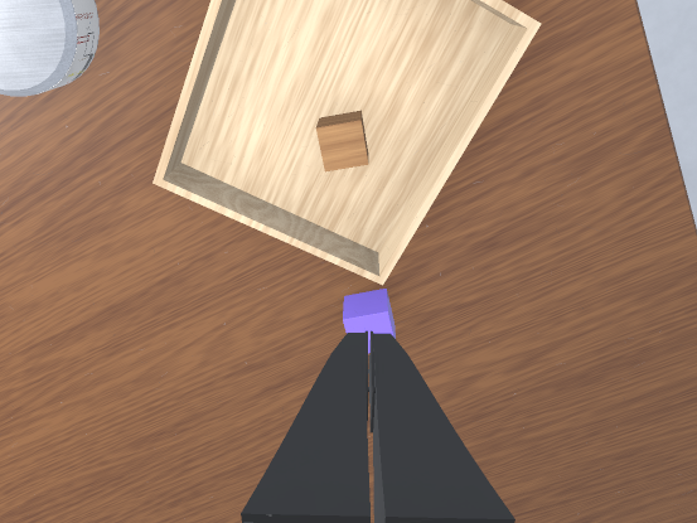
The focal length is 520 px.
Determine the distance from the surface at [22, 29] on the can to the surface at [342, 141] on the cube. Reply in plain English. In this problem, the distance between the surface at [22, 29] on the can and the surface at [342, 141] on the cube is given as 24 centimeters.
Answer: A string stretched from the surface at [22, 29] on the can to the surface at [342, 141] on the cube would measure 24 centimeters.
